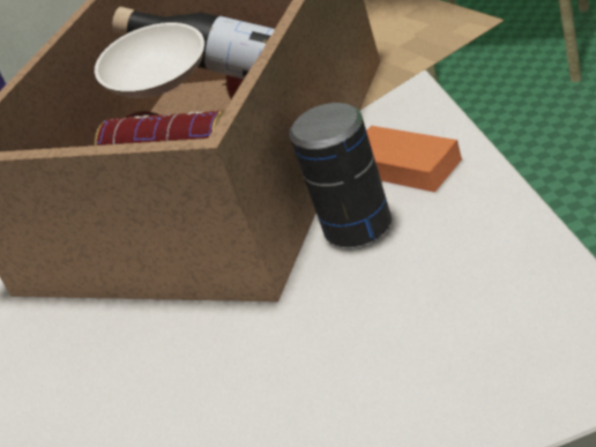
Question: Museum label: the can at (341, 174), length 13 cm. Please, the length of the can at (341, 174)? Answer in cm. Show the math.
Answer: Real size ≈ 13.0 cm (given)
So the length is 13.0 cm.
